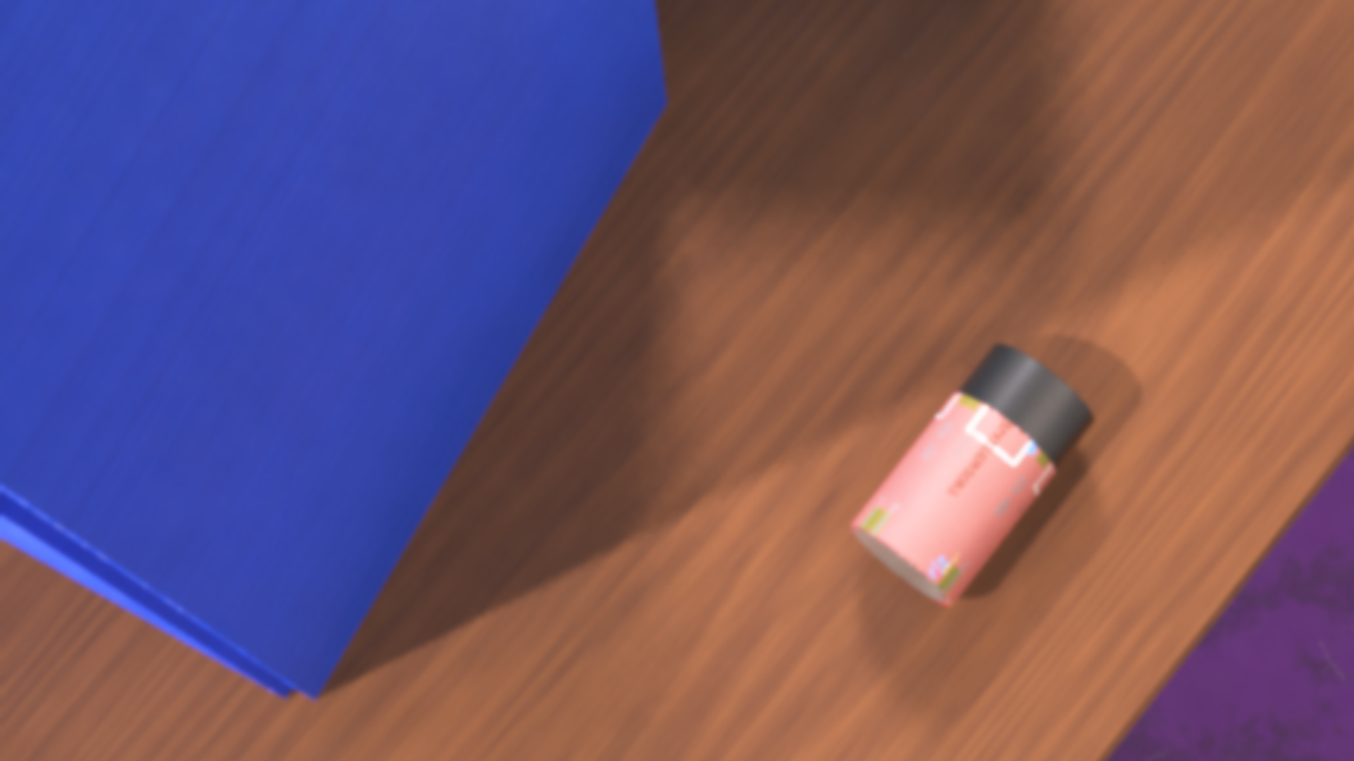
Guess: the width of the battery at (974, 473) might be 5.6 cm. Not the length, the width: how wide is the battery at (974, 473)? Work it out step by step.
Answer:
Depth ≈ 76.9 cm
Endpoints: (925, 434), (1022, 510)
Size in the image = √((1022 − 925)² + (510 − 434)²) = 123 px
Focal length ≈ 3020 px
Actual size = depth × size in the image ÷ focal length = 76.9 × 123 ÷ 3020 = 3.1 cm
